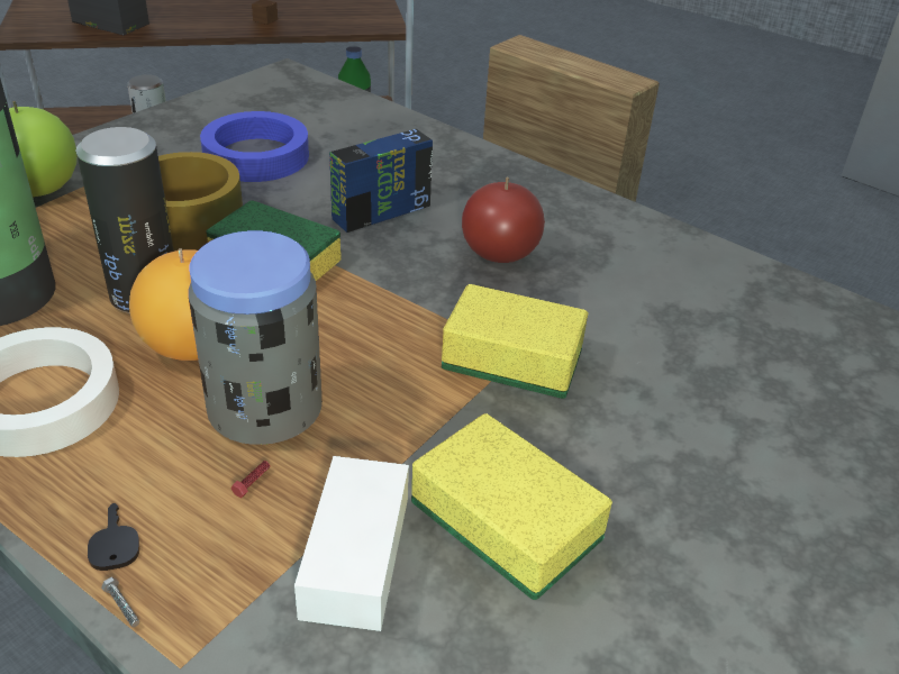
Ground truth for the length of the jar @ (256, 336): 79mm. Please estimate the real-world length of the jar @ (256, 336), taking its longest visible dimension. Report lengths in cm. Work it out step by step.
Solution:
Real span: about 7.9 cm (as stated)
So the length is 7.9 cm.
